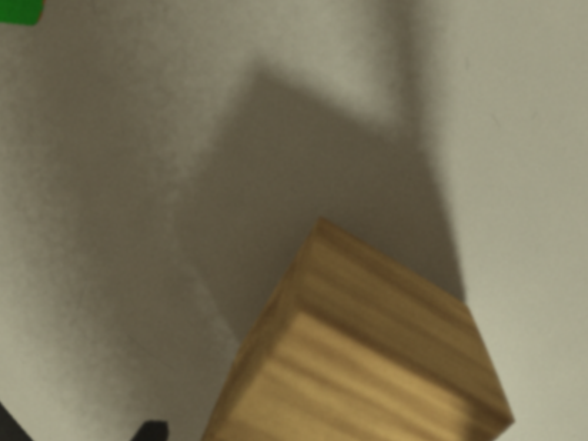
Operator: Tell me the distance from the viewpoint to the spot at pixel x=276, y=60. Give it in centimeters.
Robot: 9 centimeters
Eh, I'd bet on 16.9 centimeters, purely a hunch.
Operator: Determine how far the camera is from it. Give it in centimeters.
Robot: 9 centimeters
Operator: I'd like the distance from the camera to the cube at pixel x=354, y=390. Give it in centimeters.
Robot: 6.2 centimeters
